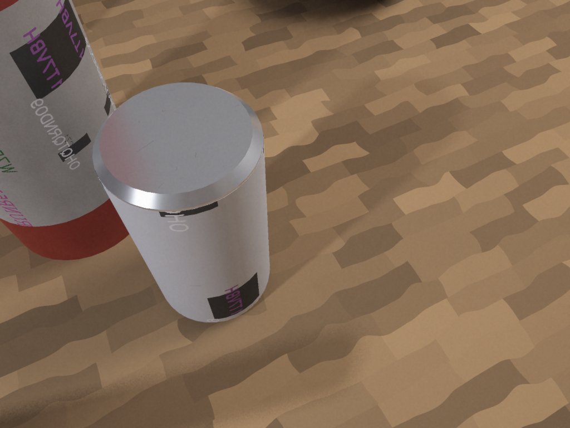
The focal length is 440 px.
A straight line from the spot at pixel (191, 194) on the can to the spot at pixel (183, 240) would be 0.026 m long.
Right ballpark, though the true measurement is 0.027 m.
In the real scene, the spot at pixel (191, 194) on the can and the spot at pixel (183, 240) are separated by 0.027 m, point to point.
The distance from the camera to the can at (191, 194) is 0.162 m.
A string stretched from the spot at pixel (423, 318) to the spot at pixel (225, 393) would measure 0.126 m.
